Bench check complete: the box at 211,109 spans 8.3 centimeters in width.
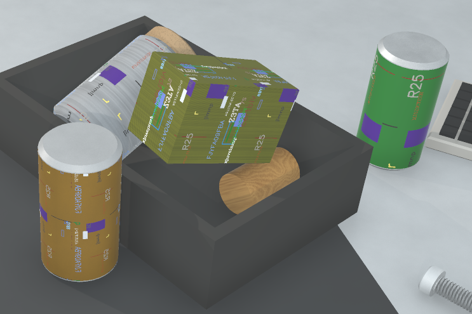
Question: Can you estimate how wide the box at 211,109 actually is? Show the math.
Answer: Real size = 8.3 cm (your figure)
No estimate is needed, so the answer is 8.3 cm.
